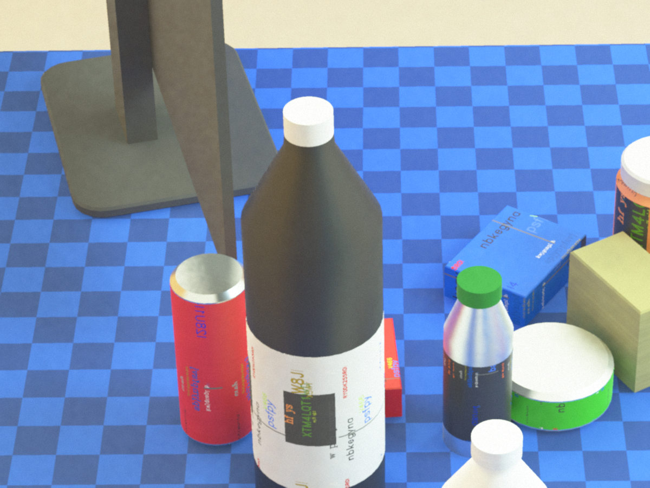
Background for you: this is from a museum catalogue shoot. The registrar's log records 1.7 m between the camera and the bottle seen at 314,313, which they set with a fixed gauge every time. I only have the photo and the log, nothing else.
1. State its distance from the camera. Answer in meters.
1.7
